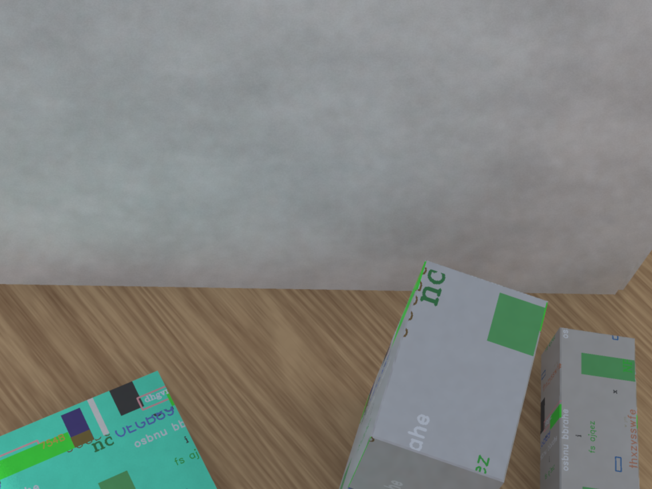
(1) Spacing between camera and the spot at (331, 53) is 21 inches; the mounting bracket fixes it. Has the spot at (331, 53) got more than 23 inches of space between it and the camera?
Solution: nope
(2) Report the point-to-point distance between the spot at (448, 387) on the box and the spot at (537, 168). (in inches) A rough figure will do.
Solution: It comes to 6 inches.
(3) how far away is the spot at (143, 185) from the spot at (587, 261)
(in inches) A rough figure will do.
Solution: It comes to 10 inches.
